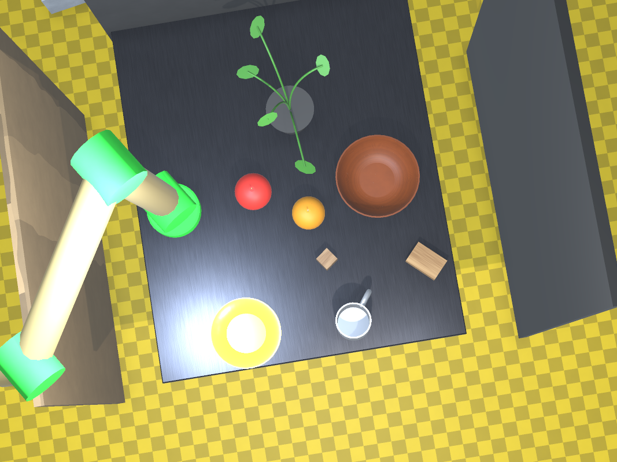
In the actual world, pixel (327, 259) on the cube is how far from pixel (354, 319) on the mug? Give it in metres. 0.13 meters
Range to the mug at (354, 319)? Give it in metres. 2.61 meters
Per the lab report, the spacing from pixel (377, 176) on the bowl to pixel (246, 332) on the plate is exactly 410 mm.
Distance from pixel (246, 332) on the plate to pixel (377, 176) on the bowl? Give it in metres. 0.41 meters
